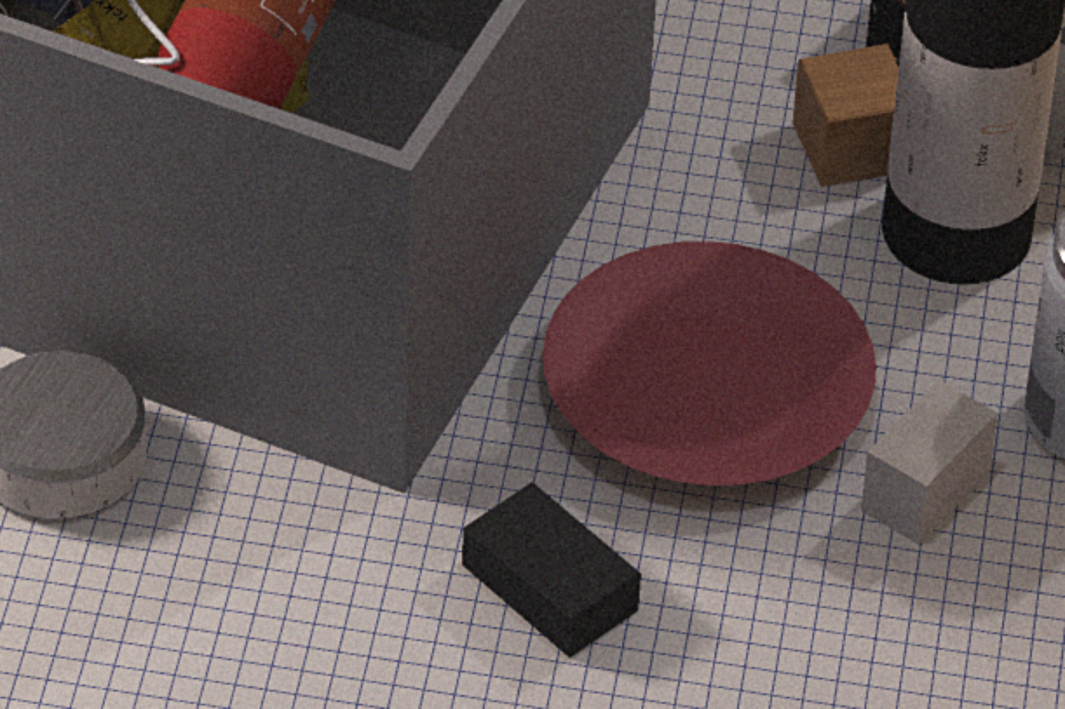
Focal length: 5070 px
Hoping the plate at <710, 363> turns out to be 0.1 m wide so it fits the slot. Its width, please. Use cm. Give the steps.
Distance ≈ 248.4 cm
Opposite edges: (544, 342), (874, 383)
Apparent size = √((874 − 544)² + (383 − 342)²) = 333 px
Physical size = distance × apparent size ÷ focal length = 248.4 × 333 ÷ 5070 = 16.3 cm
